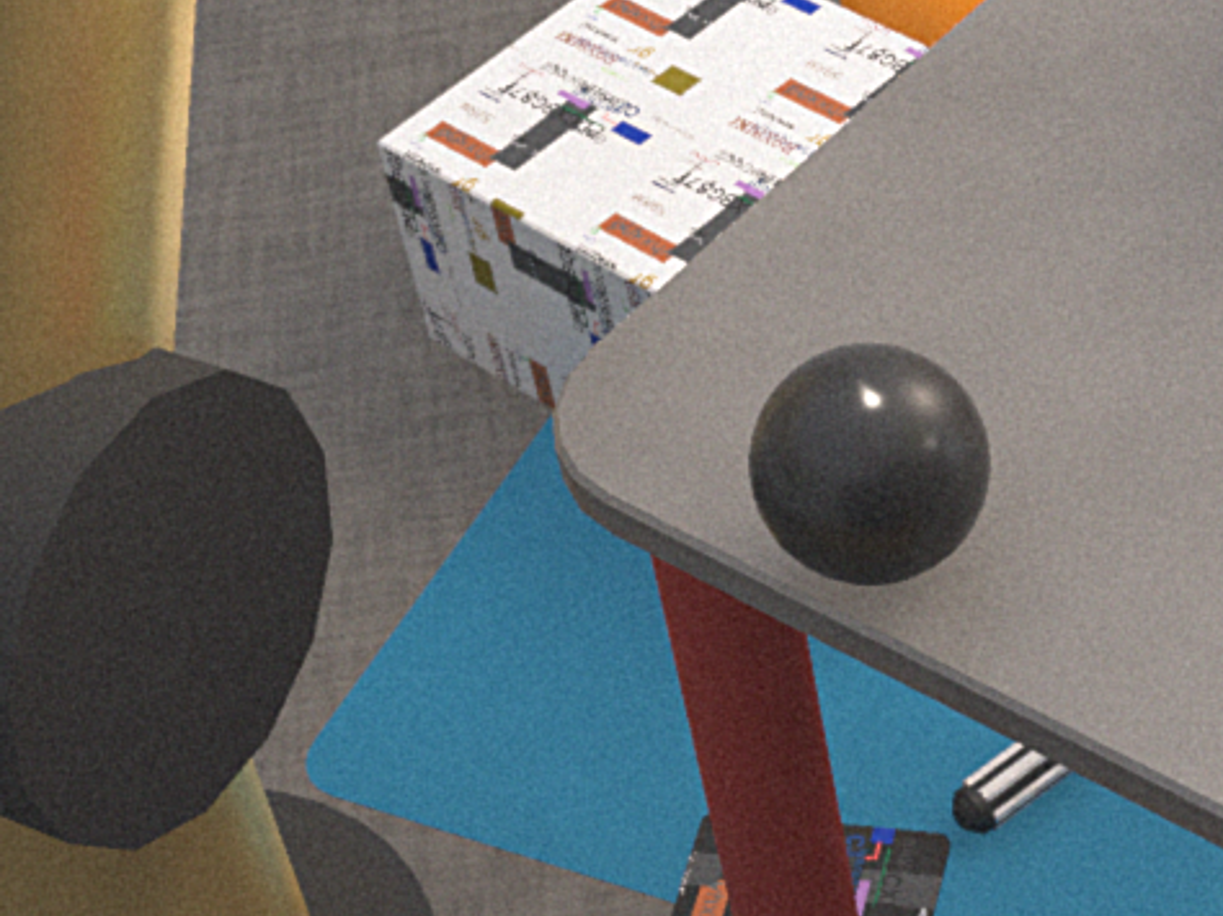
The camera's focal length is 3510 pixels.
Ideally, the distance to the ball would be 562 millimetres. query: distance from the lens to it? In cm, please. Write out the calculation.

Actual size: about 3.0 cm
Edges: (749, 464), (989, 464)
Apparent size = 989 - 749 = 240 px
Distance from the camera = focal length * actual size / apparent size = 3510 * 3.0 / 240 = 43.9 cm
